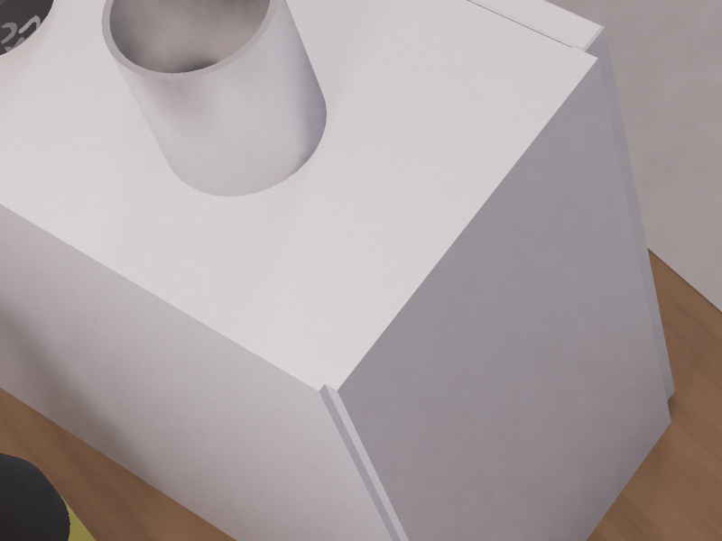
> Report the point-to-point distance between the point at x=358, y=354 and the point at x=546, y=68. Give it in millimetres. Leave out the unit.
138
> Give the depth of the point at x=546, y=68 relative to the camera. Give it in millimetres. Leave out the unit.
796
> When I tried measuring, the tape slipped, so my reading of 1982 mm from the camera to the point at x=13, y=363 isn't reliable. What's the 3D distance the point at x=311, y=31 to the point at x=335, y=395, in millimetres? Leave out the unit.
164
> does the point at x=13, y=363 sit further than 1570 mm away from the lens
No
